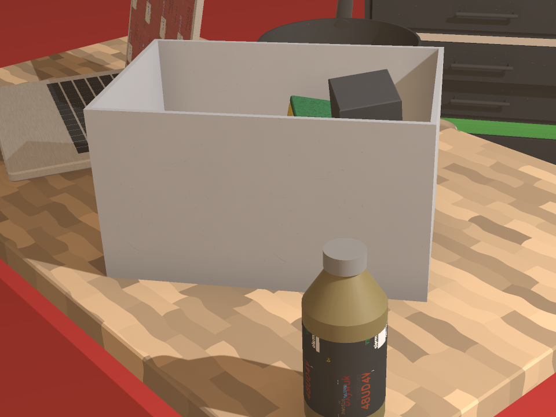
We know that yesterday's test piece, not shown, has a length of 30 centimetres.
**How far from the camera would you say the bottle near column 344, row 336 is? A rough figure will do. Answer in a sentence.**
The range from the camera to the bottle near column 344, row 336 is 61 centimetres.

